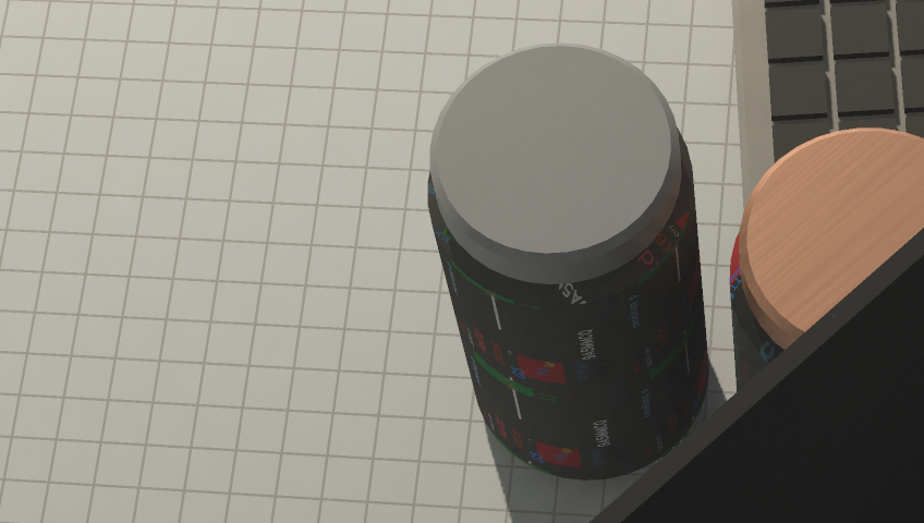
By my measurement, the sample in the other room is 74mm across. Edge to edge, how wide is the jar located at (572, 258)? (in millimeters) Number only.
65
